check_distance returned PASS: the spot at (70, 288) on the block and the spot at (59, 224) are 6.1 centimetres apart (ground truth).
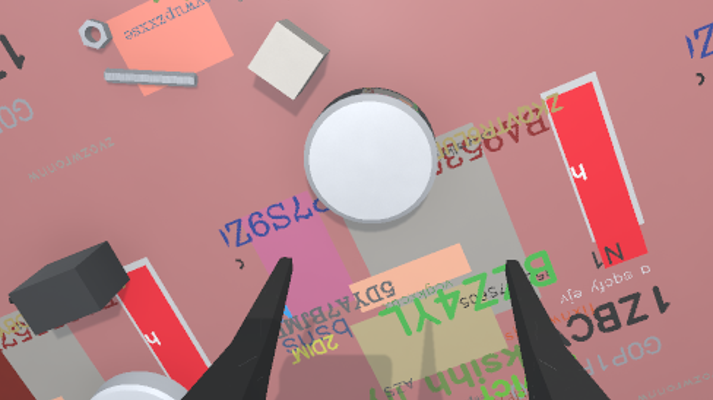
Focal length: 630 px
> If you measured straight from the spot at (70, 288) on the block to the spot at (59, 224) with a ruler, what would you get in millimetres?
61 mm
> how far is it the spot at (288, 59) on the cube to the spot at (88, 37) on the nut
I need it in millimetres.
136 mm
